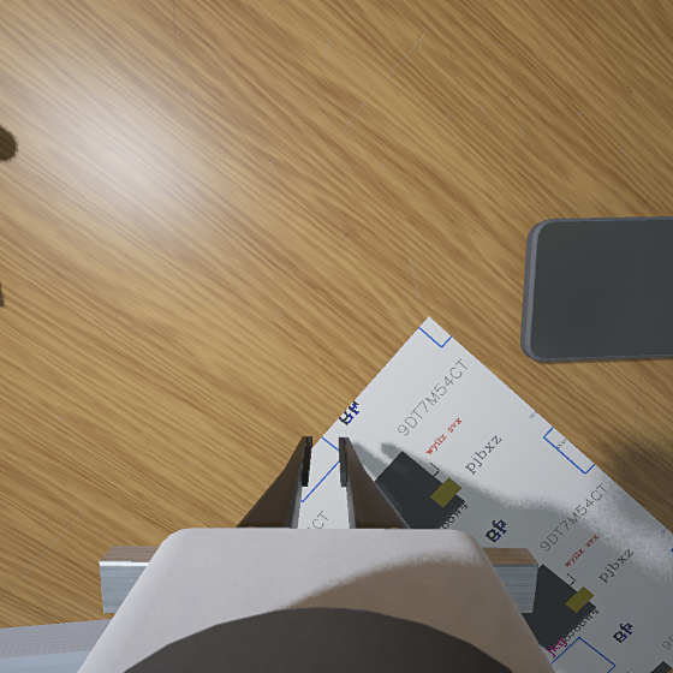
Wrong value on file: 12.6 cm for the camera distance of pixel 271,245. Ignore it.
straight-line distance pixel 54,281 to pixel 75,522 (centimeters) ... 13.9
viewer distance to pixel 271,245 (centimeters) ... 17.6
